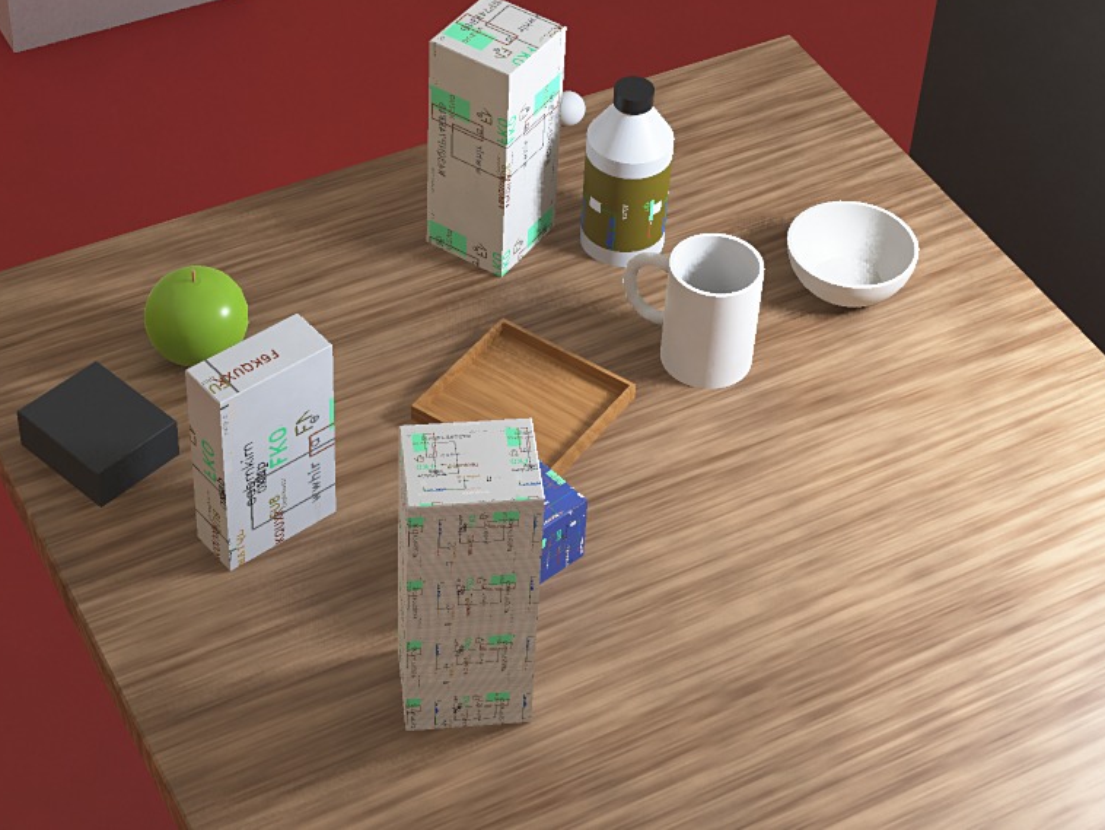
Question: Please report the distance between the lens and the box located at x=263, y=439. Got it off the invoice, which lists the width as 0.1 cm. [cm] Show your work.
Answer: 0.1 cm can't be right, so I'll go by the picture.
True size ≈ 9.6 cm
Endpoints: (191, 447), (333, 436)
Size in pixels = √((333 − 191)² + (447 − 436)²) = 142 px
Focal length ≈ 2460 px
Depth = focal length × true size ÷ size in pixels = 2460 × 9.6 ÷ 142 = 166.3 cm
